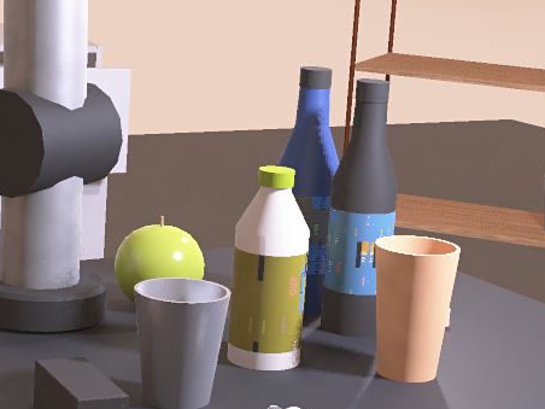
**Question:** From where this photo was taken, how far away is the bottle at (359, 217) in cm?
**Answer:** 149.6

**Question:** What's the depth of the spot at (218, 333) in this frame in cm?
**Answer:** 128.7

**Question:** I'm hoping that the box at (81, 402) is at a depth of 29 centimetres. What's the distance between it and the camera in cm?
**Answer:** 118.4

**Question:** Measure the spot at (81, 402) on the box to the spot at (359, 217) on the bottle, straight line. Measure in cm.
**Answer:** 40

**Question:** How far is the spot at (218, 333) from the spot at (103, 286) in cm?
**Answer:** 24.2

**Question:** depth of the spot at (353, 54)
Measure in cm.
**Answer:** 282.6

